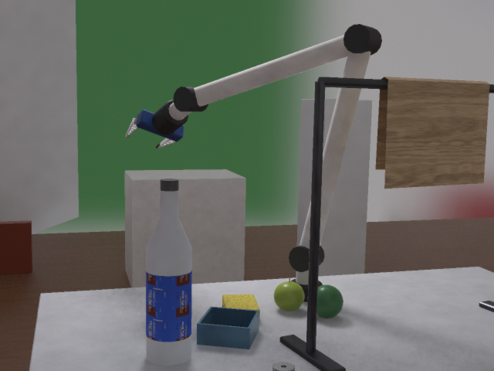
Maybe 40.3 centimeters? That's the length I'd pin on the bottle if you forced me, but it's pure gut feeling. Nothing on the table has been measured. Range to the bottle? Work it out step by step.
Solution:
Actual size ≈ 30.4 cm
Opposite edges: (169, 178), (169, 365)
Size in the image = 365 - 178 = 187 px
Focal length ≈ 620 px
Distance = focal length × actual size / size in the image = 620 × 30.4 / 187 = 100.8 cm
